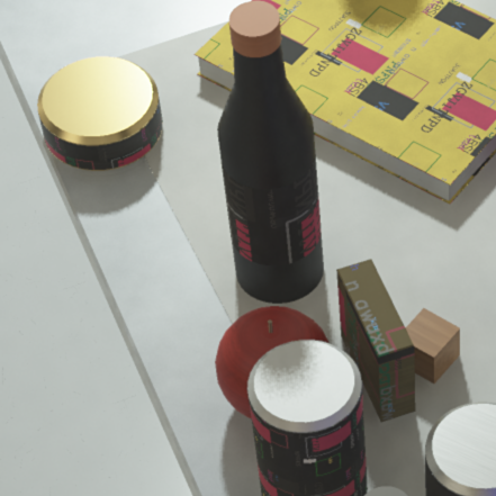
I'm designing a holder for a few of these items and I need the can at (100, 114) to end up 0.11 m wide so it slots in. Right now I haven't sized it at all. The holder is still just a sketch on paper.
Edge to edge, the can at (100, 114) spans 0.08 m.
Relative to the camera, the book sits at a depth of 1.46 m.
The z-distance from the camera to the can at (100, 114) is 1.42 m.
